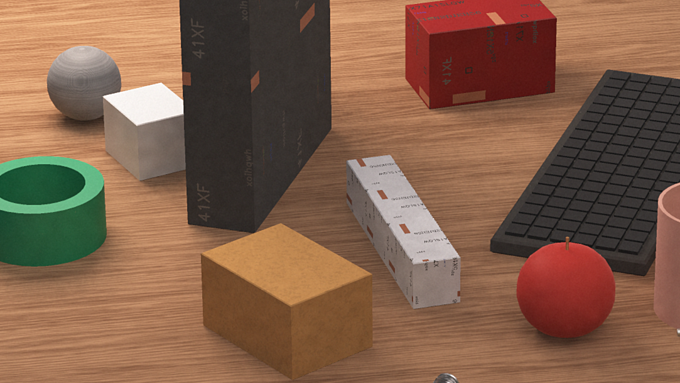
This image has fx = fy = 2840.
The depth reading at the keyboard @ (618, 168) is 242 centimeters.
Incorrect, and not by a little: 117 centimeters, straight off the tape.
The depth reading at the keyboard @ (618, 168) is 117 centimeters.
